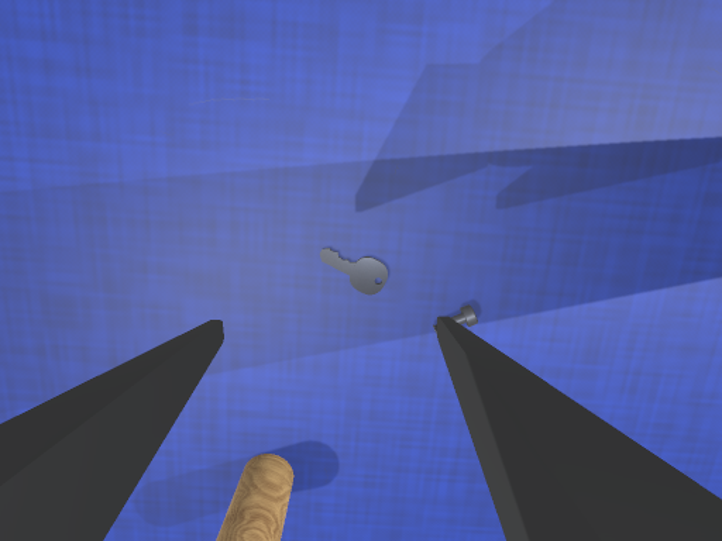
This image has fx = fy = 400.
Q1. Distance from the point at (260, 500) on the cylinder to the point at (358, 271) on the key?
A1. My estimate is 13 cm.

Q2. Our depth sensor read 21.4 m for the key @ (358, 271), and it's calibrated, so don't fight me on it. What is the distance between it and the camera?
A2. That 21.4 m doesn't fit this picture. I'd estimate 21.4 cm.

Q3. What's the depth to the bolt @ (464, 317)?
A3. Somewhere near 21.5 cm.

